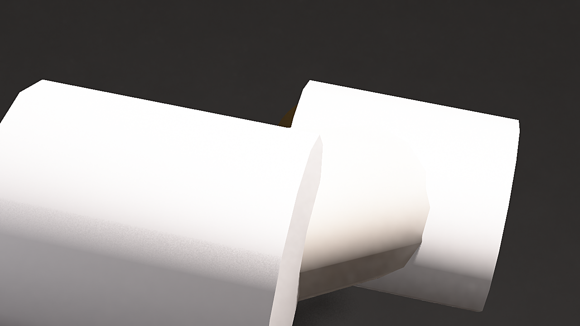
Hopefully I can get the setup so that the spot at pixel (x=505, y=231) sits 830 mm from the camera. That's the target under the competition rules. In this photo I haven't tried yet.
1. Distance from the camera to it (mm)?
1317
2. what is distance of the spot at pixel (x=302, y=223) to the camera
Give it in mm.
478
